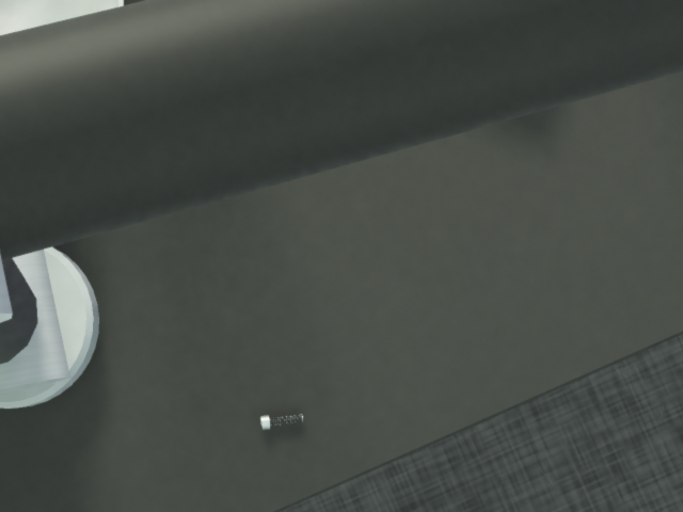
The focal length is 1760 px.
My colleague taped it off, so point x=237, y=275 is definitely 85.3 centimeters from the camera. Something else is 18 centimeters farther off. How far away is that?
It works out to 103.3 centimeters.

